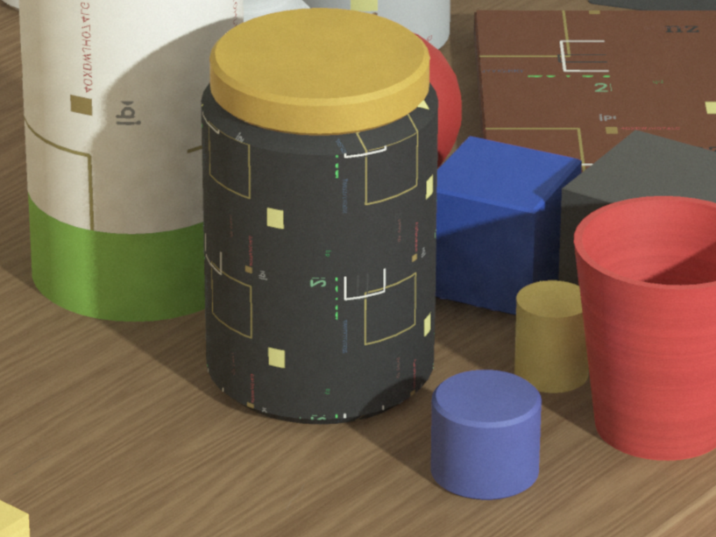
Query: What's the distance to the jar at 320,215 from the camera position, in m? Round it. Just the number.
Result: 1.3
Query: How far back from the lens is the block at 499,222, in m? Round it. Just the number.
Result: 1.4
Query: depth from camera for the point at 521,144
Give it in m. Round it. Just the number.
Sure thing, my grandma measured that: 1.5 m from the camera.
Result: 1.5
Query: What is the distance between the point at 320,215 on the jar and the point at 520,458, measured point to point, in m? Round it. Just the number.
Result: 0.1
